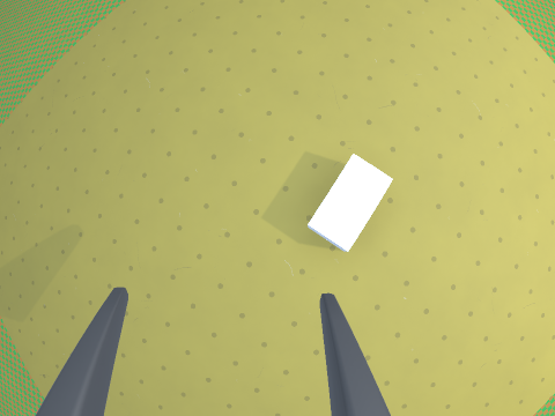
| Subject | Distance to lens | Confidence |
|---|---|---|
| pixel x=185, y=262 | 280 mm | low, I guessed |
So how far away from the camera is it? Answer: approx. 350 mm
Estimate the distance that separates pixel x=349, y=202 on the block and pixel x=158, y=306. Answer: approx. 236 mm
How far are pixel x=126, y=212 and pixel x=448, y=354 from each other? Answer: approx. 403 mm
